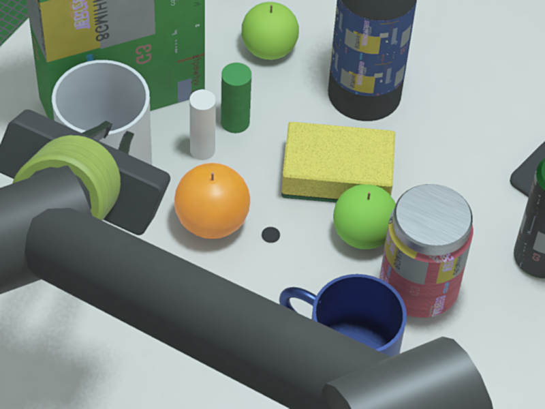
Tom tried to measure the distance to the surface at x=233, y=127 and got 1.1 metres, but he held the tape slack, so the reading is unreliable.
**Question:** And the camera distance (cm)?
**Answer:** 157

